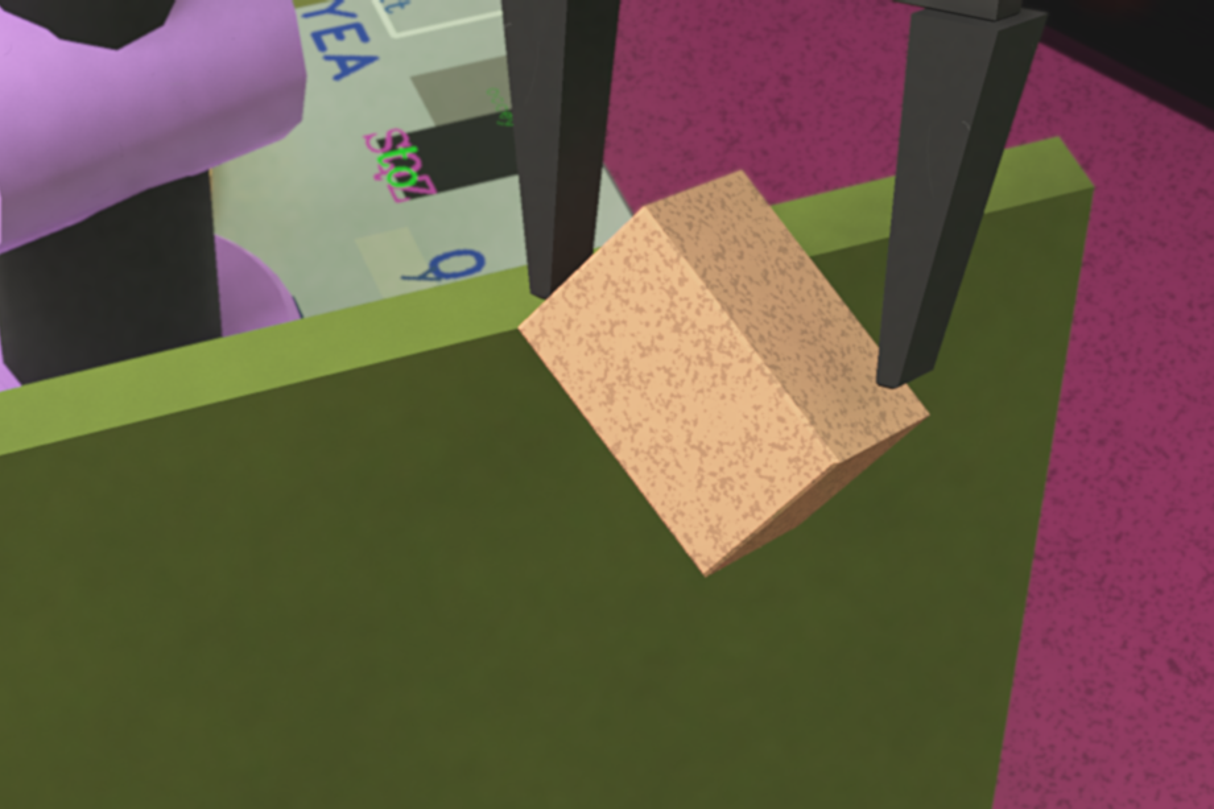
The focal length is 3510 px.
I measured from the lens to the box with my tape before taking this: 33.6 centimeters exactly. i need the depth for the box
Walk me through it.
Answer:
Depth = 33.6 cm, as given
So the depth is 33.6 cm.
